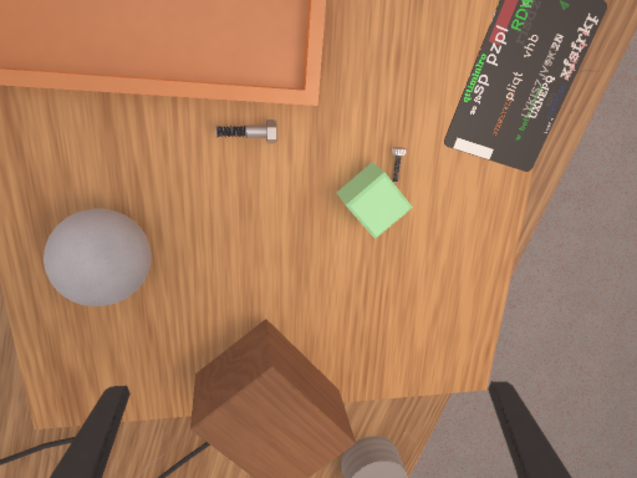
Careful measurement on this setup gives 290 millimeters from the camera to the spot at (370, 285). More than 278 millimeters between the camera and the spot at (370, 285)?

Yes

